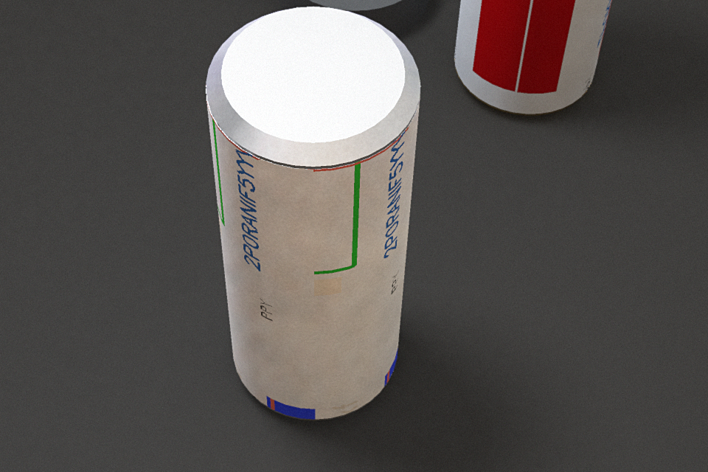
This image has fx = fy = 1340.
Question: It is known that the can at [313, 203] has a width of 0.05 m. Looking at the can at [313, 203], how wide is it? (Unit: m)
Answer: That's given as 0.05 m.

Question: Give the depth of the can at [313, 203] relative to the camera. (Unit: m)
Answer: That's 0.323 m.

